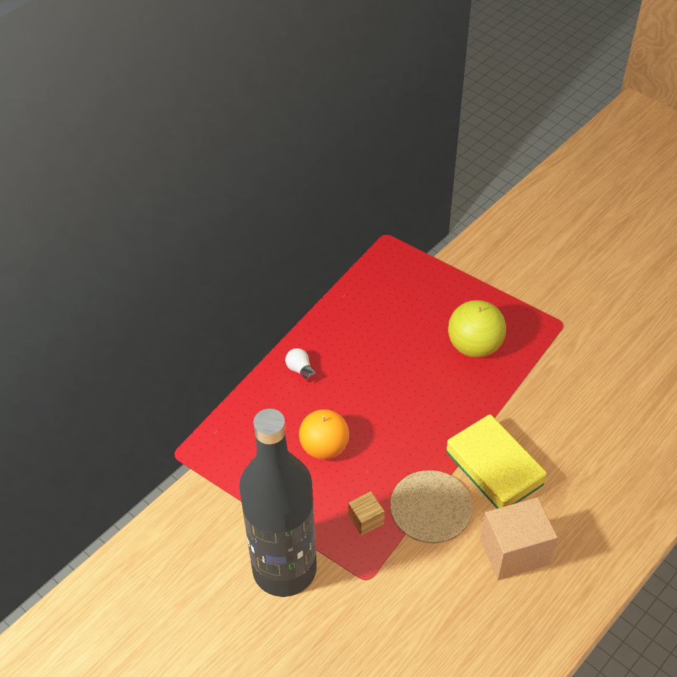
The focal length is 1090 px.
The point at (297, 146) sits 71 in from the camera.
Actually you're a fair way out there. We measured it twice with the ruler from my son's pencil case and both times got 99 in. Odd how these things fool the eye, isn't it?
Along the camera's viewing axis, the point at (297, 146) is 99 in out.
